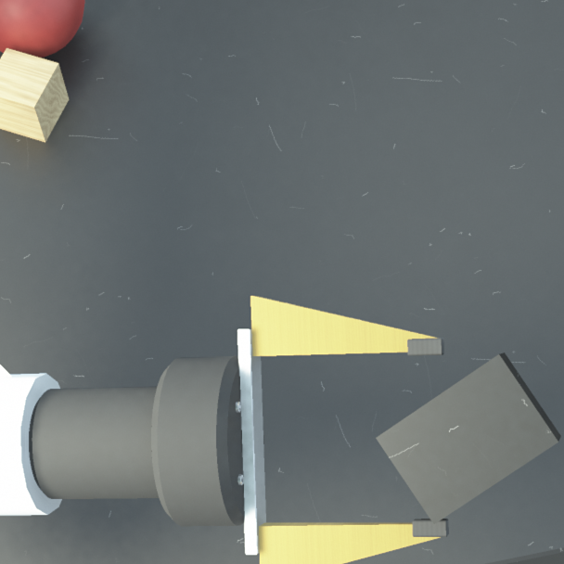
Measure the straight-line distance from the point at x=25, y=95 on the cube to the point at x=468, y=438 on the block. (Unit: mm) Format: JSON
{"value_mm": 462}

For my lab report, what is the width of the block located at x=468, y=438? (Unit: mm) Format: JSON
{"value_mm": 47}

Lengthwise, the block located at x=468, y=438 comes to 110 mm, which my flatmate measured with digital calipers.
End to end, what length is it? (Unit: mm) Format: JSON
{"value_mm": 110}

